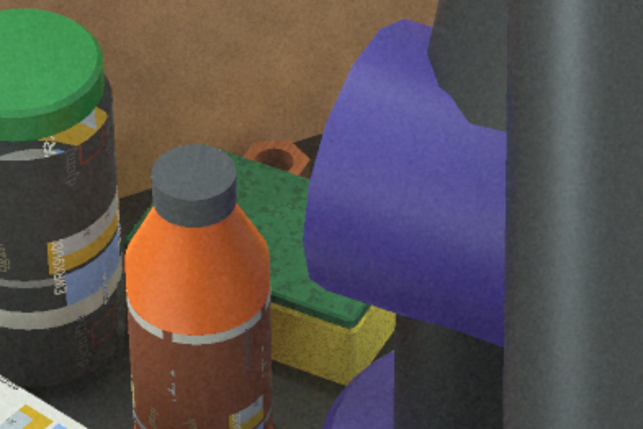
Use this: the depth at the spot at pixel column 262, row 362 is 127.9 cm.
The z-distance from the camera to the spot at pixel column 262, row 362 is 127.9 cm.
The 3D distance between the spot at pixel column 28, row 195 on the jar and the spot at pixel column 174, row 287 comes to 7.1 cm.
